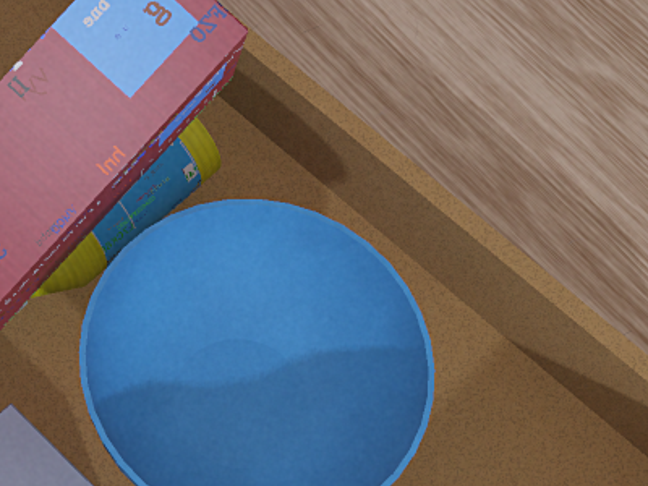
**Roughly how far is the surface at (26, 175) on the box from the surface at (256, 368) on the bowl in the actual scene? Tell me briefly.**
roughly 191 millimetres

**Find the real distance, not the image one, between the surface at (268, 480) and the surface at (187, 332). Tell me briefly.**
About 86 millimetres.

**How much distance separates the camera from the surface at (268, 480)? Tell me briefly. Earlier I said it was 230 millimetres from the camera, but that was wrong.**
Looks like 1029 millimetres.

